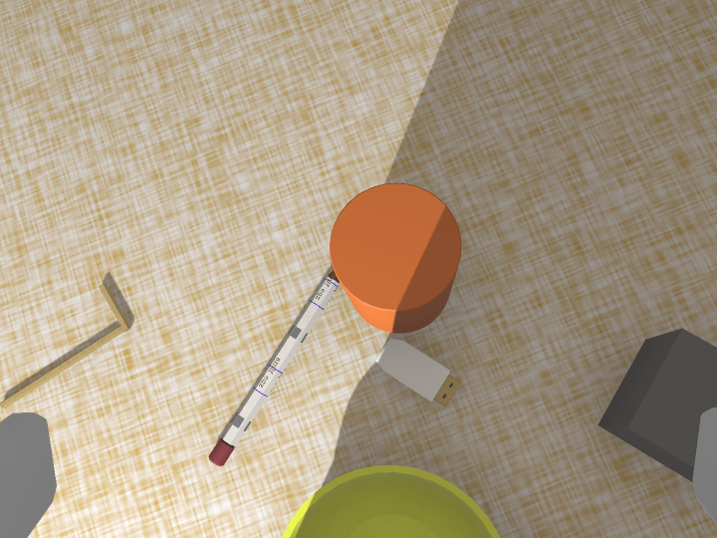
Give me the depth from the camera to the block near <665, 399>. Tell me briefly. 27.2 cm from the camera.
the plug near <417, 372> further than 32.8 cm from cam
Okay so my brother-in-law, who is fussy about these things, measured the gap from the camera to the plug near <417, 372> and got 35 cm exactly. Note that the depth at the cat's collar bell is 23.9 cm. Yes
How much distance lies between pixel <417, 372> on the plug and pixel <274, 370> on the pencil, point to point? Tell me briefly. It comes to 7.6 cm.
